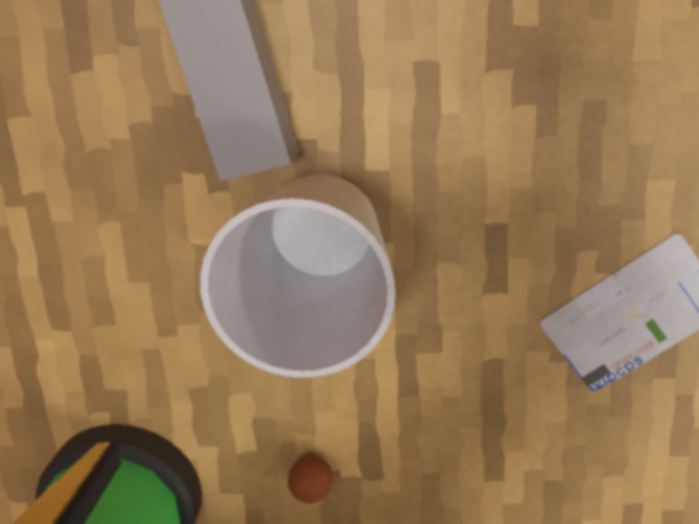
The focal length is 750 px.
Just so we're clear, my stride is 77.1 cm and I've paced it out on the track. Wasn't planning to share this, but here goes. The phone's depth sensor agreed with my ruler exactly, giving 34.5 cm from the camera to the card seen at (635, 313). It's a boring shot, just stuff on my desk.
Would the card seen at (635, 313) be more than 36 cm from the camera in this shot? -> No
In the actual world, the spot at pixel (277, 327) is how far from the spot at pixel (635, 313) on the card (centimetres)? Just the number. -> 16.7
